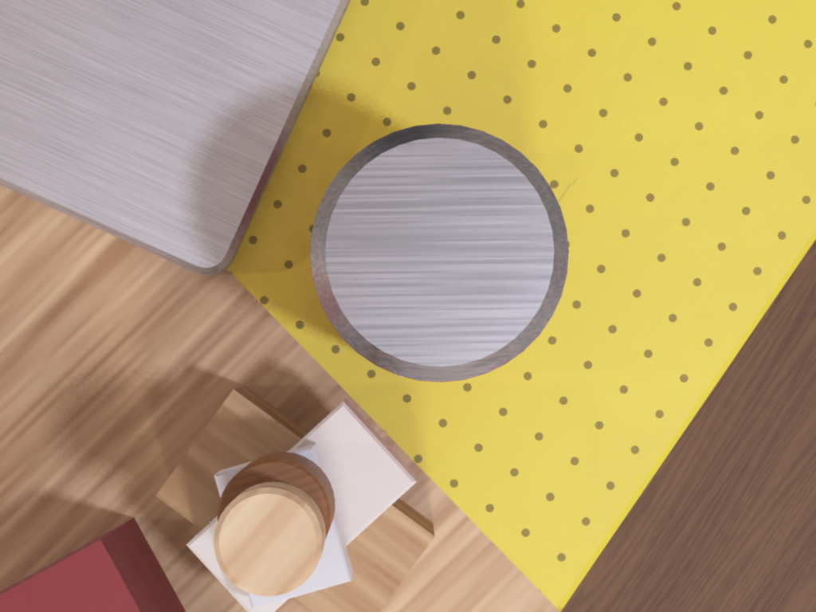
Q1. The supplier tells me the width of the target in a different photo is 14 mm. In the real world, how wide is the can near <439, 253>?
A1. approx. 65 mm

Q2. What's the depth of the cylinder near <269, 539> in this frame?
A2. approx. 492 mm

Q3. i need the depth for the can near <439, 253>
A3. approx. 521 mm

